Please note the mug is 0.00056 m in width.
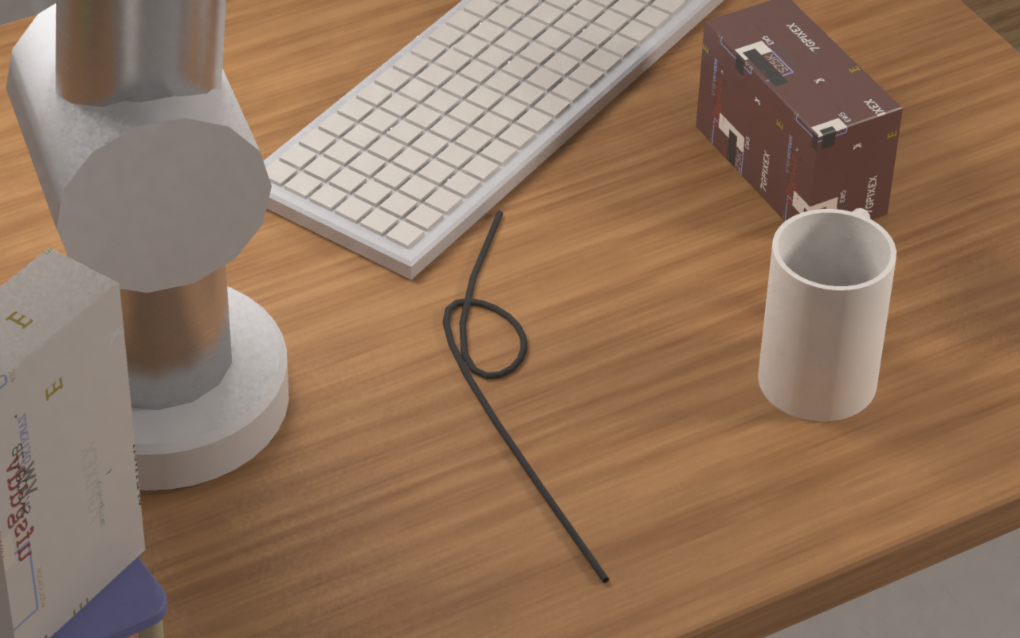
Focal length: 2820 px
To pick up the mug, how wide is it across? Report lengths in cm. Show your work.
0.00056 m can't be right, so I'll go by the picture.
Distance from the camera ~ 153.9 cm
Opposite edges: (766, 306), (886, 320)
Apparent size = sqrt((886 - 766)**2 + (320 - 306)**2) = 121 px
True size = distance from the camera * apparent size / focal length = 153.9 * 121 / 2820 = 6.6 cm
